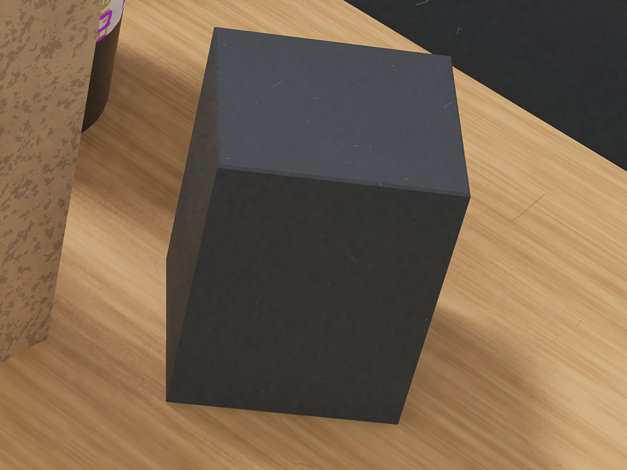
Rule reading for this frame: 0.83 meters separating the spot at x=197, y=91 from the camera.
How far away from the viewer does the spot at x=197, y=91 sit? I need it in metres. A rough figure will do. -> 0.83 meters
